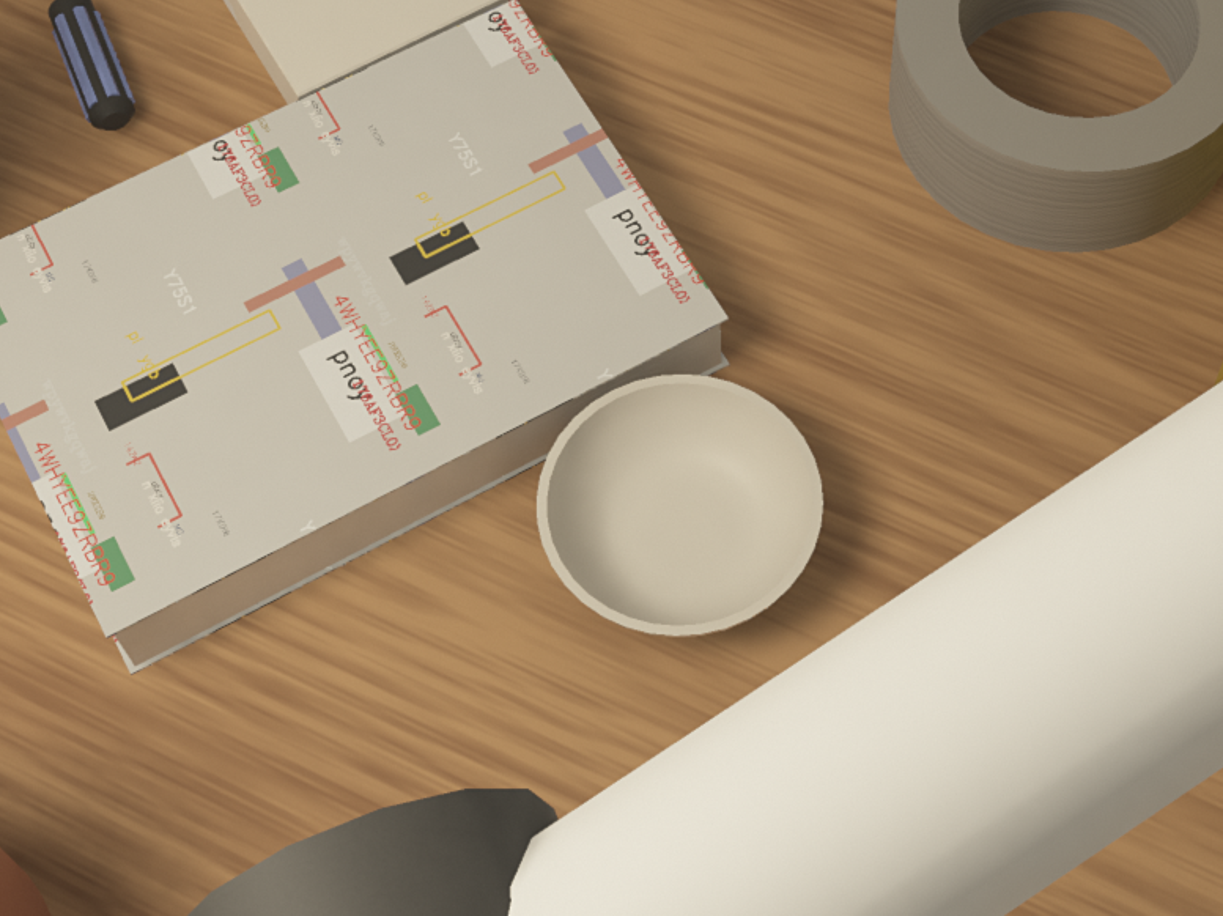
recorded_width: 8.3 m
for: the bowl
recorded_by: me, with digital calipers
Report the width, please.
It looks closer to 8.3cm, so I'd double-check that 8.3 m.
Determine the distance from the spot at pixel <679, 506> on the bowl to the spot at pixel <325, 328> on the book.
12cm
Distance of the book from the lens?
71.1cm
